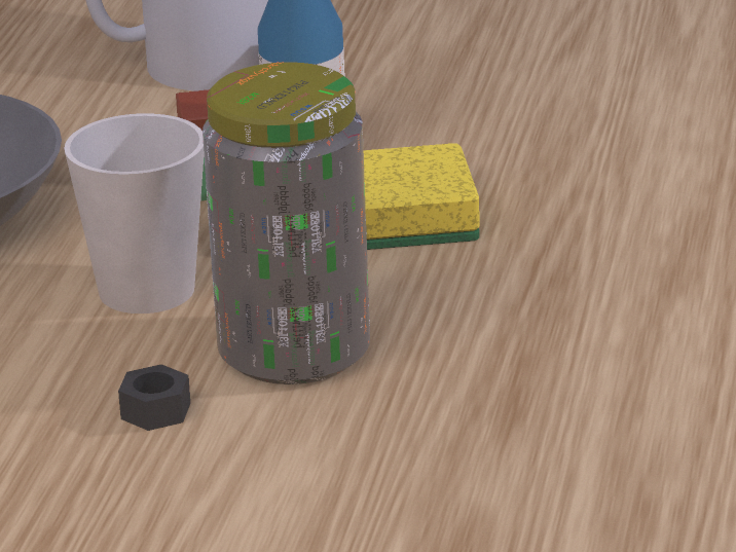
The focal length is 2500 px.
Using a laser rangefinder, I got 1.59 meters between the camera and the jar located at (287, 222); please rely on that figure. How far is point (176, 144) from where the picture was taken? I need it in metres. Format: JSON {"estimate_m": 1.76}
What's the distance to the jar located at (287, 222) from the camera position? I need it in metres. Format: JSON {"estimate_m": 1.59}
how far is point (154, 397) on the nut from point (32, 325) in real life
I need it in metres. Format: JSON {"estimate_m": 0.17}
